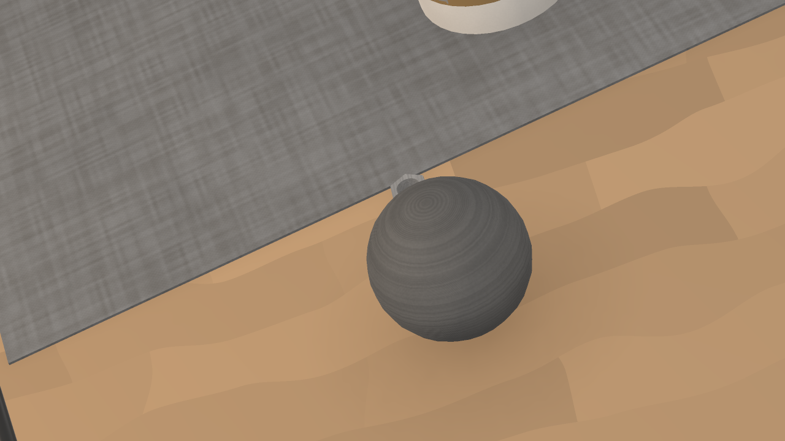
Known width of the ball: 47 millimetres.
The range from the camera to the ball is 610 millimetres.
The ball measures 47 millimetres across.
